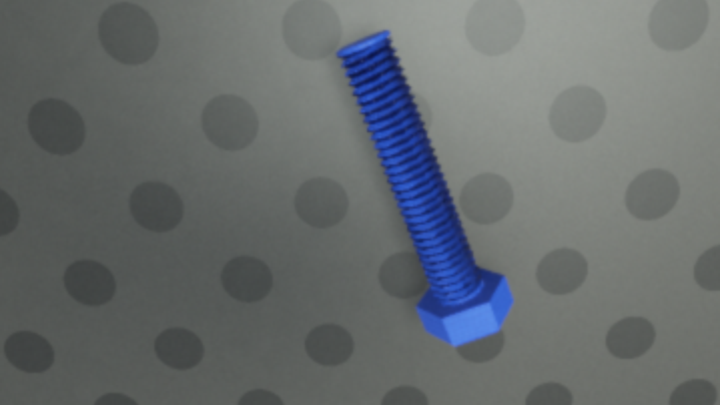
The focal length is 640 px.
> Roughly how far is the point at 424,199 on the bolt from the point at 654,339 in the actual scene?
The Euclidean distance from the point at 424,199 on the bolt to the point at 654,339 measures 12.7 cm.
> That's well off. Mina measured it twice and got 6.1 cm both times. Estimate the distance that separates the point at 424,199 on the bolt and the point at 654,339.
The vector from the point at 424,199 on the bolt to the point at 654,339 has a length of 6.1 cm.
